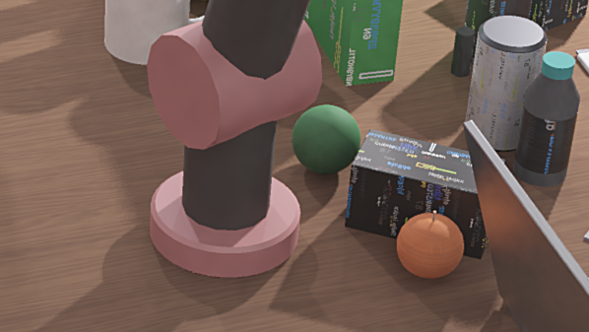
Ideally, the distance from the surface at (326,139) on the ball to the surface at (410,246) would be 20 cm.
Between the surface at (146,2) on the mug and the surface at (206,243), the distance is 36 cm.
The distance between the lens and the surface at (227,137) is 175 cm.
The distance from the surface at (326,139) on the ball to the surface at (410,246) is 16 cm.
